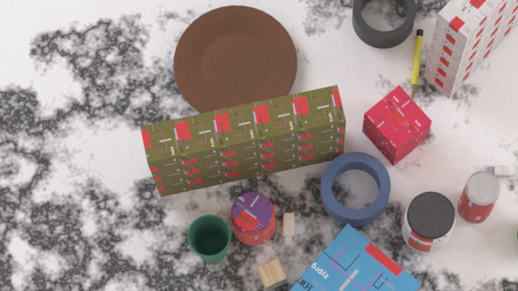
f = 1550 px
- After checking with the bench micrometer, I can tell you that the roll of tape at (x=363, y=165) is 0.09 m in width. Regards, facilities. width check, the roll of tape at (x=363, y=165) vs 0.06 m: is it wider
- Yes
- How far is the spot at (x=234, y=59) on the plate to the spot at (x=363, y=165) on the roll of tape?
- As the crow flies, the spot at (x=234, y=59) on the plate to the spot at (x=363, y=165) on the roll of tape is 0.23 m.
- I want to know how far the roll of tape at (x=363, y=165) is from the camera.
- The roll of tape at (x=363, y=165) has a depth from the camera of 2.02 m.
